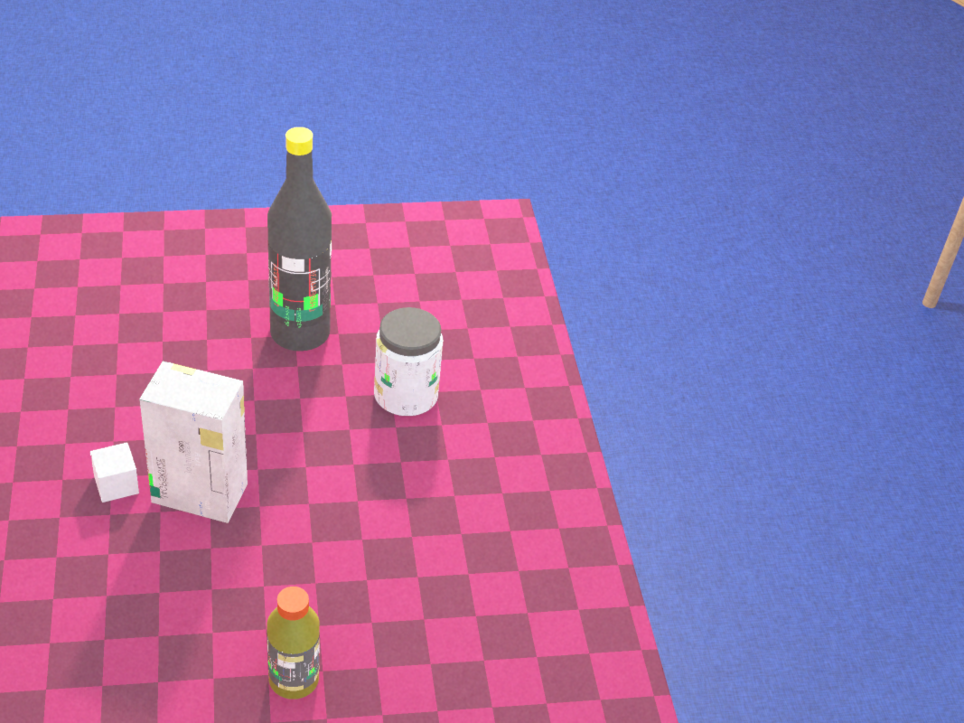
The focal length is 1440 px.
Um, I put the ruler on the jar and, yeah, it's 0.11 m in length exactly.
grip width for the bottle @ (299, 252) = 0.06 m
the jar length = 0.11 m
